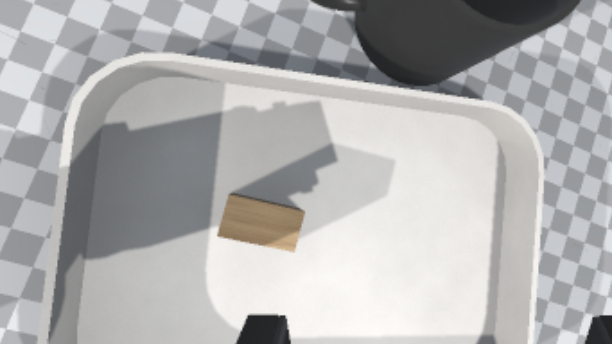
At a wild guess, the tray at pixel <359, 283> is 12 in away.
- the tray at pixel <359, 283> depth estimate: 9.7 in
